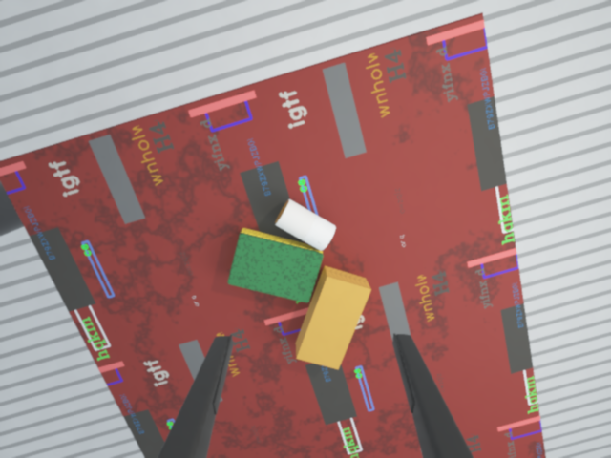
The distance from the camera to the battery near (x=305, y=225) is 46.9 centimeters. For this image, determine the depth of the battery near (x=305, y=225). It's 46.9 centimeters.
